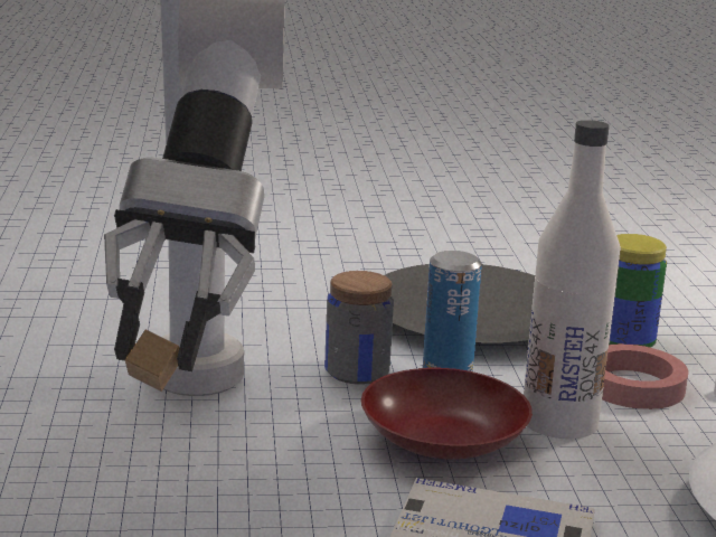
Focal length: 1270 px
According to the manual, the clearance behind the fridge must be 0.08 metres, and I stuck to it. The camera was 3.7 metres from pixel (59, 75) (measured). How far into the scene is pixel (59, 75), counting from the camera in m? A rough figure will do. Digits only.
3.7
